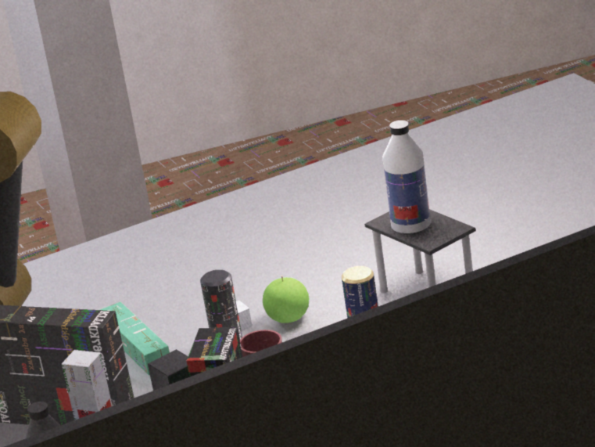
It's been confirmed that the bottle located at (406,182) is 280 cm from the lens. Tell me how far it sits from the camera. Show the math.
Distance from the camera ≈ 280.0 cm, as given
Answer: 280.0 cm
